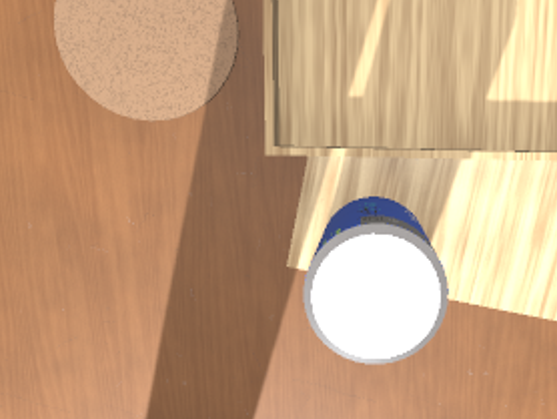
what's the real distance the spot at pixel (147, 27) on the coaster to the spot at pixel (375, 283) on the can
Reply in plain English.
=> The direct distance between the spot at pixel (147, 27) on the coaster and the spot at pixel (375, 283) on the can works out to 21.7 cm.
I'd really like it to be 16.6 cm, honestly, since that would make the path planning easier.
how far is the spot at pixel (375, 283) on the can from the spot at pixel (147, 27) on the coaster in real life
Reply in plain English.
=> The vector from the spot at pixel (147, 27) on the coaster to the spot at pixel (375, 283) on the can has a length of 21.7 cm.
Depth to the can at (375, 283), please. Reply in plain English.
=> The can at (375, 283) sits 28.4 cm from the camera.
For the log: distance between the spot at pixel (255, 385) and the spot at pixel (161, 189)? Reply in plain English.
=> Between the spot at pixel (255, 385) and the spot at pixel (161, 189), the distance is 13.9 cm.
